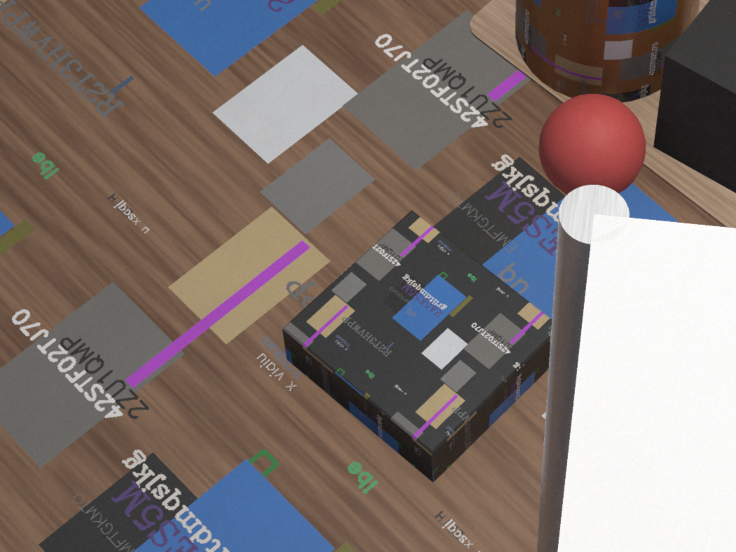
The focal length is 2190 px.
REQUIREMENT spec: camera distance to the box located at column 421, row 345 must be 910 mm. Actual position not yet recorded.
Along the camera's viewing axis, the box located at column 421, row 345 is 868 mm out.
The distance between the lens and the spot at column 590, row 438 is 531 mm.
